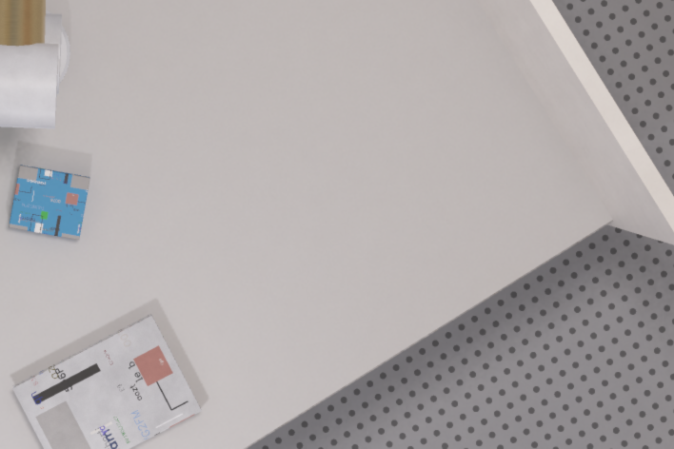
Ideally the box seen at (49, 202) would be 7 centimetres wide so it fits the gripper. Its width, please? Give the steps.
Depth ≈ 353.3 cm
Edge pixels: (14, 195), (84, 208)
Size in the image = √((84 - 14)² + (208 - 195)²) = 71 px
Focal length ≈ 2930 px
True size = depth · size in the image / focal length = 353.3 · 71 / 2930 = 8.6 cm
